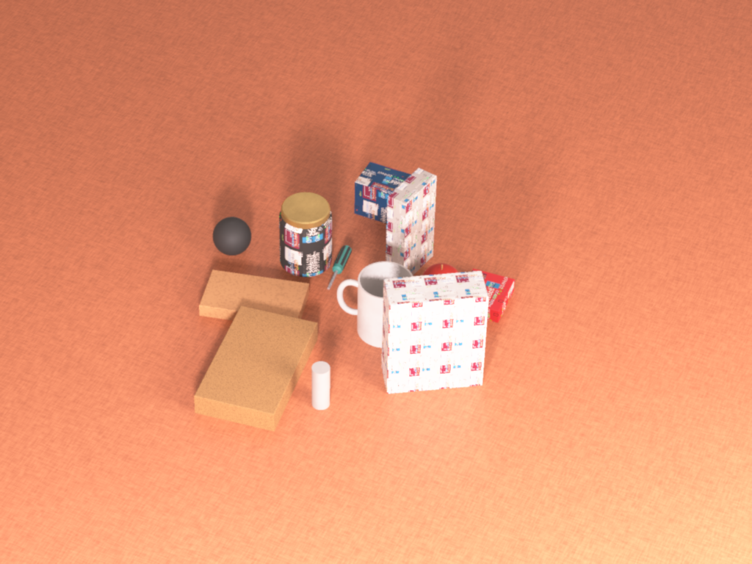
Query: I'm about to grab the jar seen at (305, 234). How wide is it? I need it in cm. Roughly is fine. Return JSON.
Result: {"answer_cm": 9}
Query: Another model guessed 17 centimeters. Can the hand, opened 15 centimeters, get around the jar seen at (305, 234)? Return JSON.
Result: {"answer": true}
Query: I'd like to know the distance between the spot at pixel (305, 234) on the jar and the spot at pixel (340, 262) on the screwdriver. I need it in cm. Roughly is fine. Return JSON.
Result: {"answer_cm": 10}
